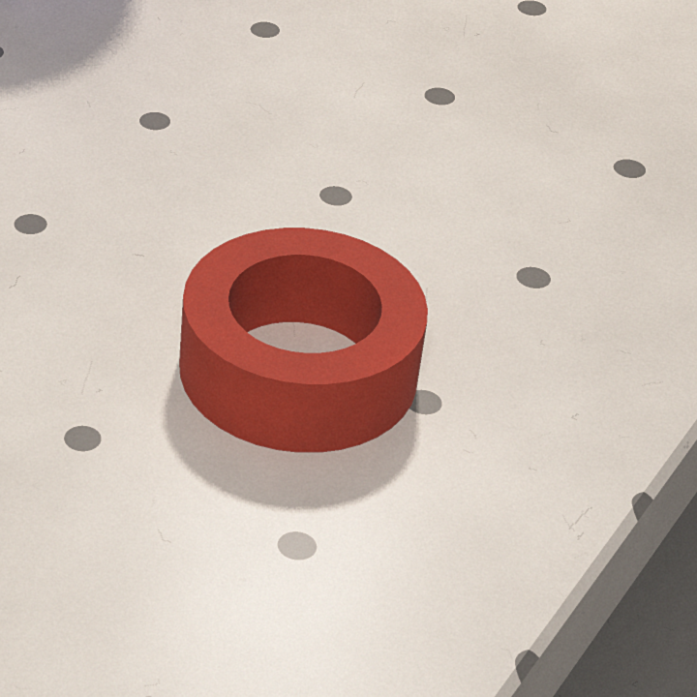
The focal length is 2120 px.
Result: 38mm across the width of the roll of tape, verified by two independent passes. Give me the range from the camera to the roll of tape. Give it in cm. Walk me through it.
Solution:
Actual size ≈ 3.8 cm (your figure)
Endpoints: (181, 326), (421, 353)
Size in the image = √((421 - 181)² + (353 - 326)²) = 242 px
Distance from the camera = focal length × actual size / size in the image = 2120 × 3.8 / 242 = 33.3 cm
